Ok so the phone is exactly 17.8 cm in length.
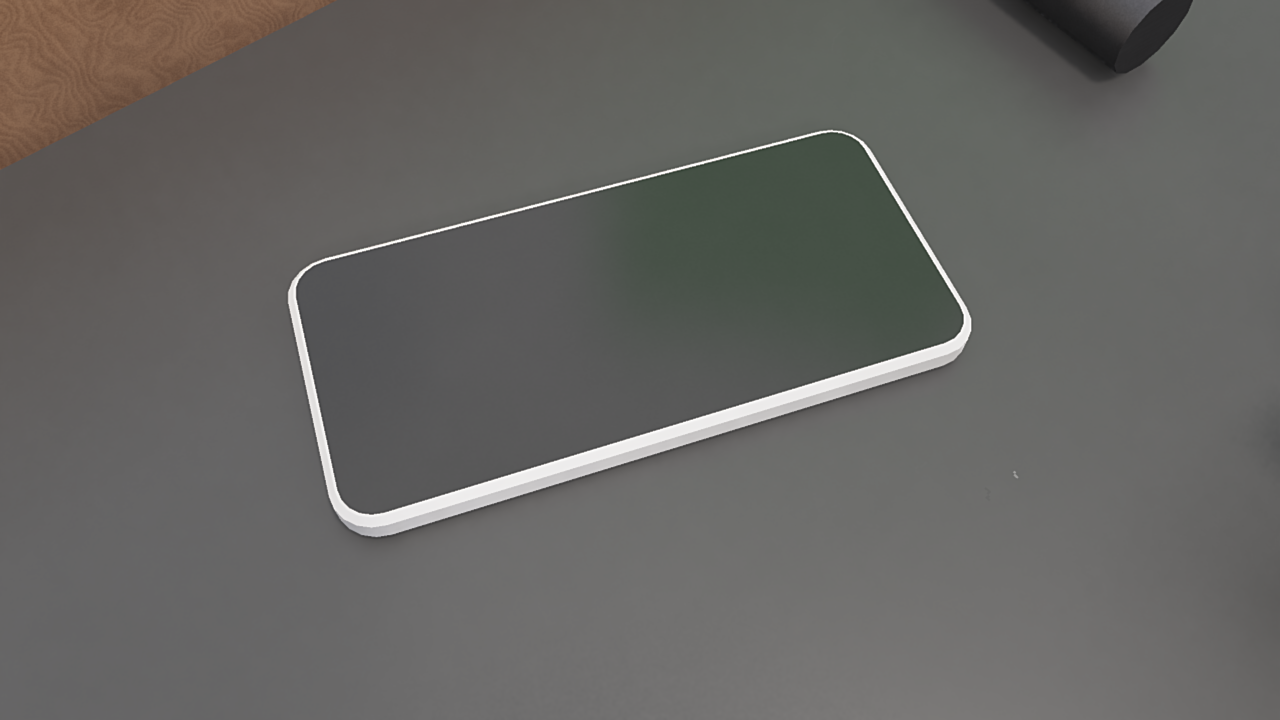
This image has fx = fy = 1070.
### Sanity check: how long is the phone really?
According to the information above, 17.8 cm.

